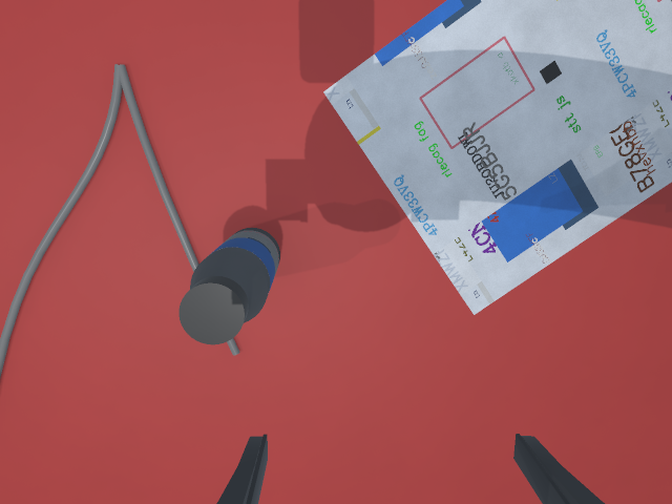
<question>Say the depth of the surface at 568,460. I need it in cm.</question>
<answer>38.3</answer>
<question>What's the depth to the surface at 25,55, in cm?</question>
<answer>29.8</answer>
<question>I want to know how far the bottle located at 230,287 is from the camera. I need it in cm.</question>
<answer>20</answer>
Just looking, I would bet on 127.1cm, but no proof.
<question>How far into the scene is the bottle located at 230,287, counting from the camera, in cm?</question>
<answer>20</answer>
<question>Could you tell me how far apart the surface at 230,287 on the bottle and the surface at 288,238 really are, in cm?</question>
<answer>13.5</answer>
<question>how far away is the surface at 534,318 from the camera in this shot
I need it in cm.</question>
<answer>35.5</answer>
